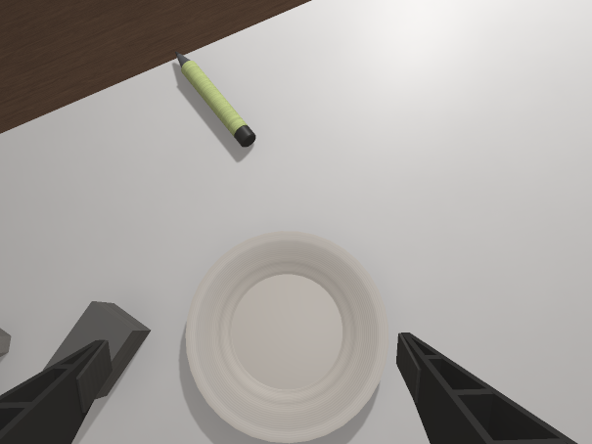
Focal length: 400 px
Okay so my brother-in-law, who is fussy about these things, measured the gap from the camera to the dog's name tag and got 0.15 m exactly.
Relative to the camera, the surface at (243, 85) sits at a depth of 0.42 m.
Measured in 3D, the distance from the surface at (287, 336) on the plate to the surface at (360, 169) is 0.171 m.
